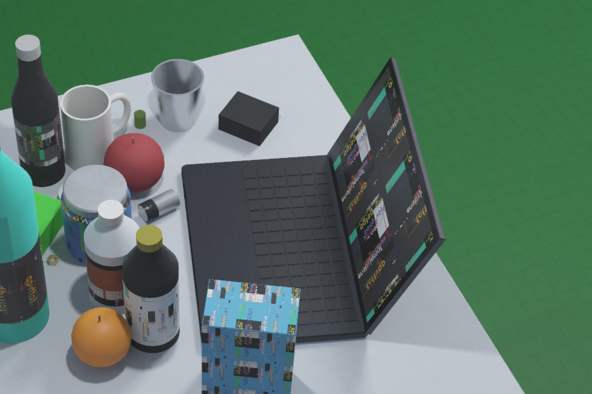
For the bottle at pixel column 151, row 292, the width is 6 cm.
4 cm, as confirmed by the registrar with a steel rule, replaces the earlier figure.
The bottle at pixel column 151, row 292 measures 4 cm across.
